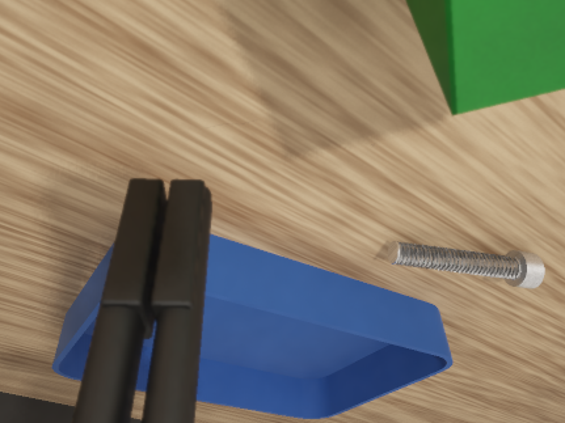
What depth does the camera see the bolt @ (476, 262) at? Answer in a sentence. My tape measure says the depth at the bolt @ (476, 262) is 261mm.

The depth is 261mm.

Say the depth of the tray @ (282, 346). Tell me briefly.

Depth: 364mm.

